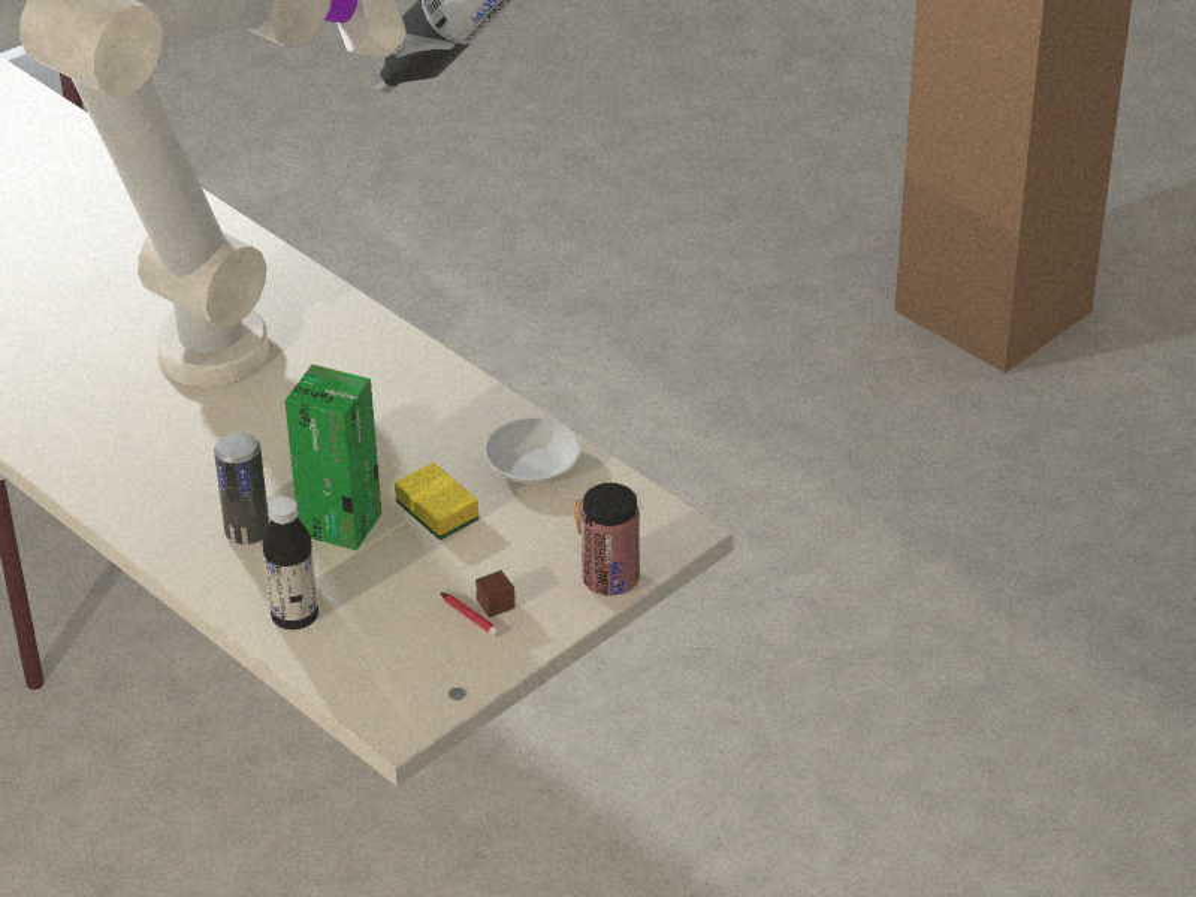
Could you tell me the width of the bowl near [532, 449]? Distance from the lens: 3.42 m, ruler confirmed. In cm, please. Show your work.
Distance from the camera = 342.0 cm, as given
Edges: (485, 450), (579, 450)
Apparent size = 579 - 485 = 94 px
Focal length ≈ 2860 px
True size = distance from the camera * apparent size / focal length = 342.0 * 94 / 2860 = 11.2 cm
